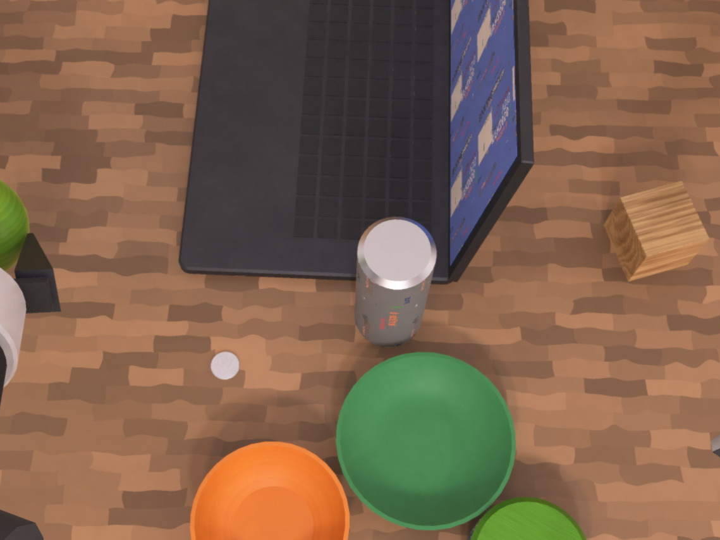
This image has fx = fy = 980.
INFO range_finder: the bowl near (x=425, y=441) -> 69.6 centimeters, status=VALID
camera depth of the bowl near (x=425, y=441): 69.6 centimeters
